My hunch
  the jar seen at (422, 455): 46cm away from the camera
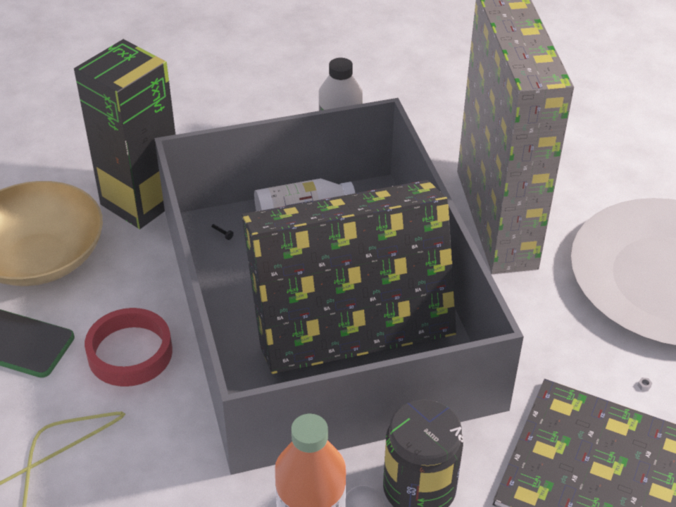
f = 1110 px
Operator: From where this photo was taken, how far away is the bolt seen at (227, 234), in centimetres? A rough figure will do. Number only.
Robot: 134
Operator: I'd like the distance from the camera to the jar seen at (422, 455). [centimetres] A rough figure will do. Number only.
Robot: 100
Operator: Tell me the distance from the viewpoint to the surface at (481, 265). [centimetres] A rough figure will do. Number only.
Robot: 115
